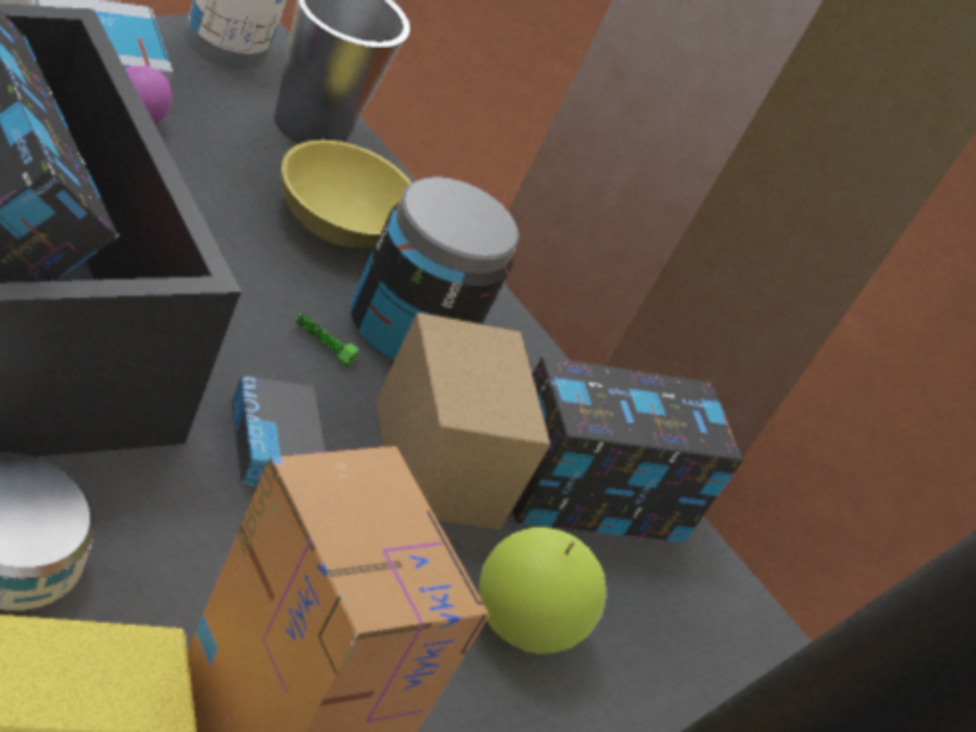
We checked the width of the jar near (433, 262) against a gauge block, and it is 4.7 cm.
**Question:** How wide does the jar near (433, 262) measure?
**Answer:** 4.7 cm

